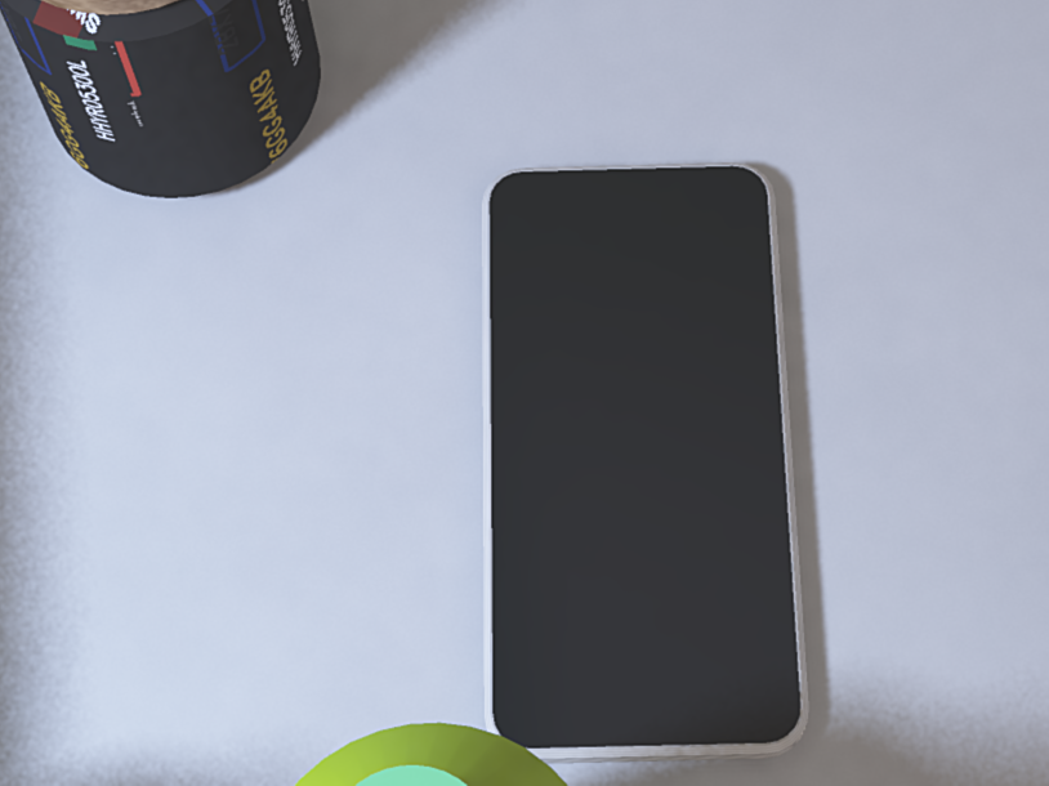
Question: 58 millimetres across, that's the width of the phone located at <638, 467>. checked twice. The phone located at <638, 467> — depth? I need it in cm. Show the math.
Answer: Real span ≈ 5.8 cm (your figure)
Endpoints: (484, 466), (792, 459)
Span in the image = √((792 - 484)² + (466 - 459)²) = 308 px
Focal length ≈ 2220 px
Distance = focal length × real span / span in the image = 2220 × 5.8 / 308 = 41.8 cm
